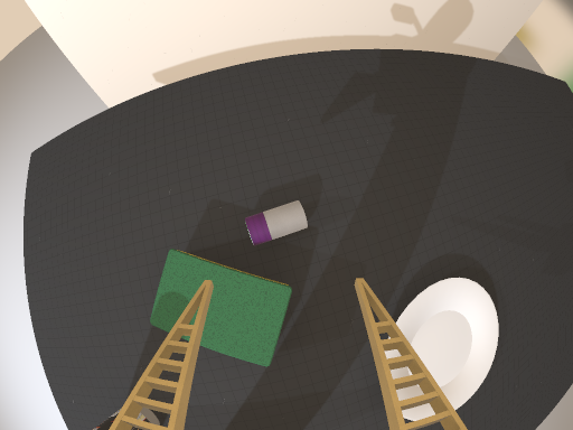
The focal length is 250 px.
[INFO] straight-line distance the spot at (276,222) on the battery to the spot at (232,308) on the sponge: 79 millimetres
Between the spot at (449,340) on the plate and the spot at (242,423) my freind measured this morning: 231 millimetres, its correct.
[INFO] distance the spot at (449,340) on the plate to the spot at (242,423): 231 millimetres
